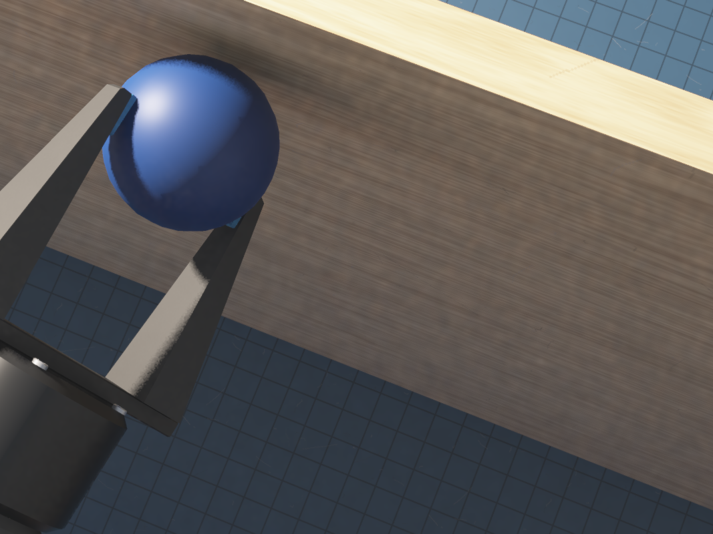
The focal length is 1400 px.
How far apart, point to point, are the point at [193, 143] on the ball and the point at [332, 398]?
I get 81 cm.
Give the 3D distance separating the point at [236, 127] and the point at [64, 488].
The distance is about 12 cm.
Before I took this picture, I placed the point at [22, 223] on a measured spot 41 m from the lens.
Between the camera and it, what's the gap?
I think there's been a mix-up: it looks like 41 cm, not 41 m.
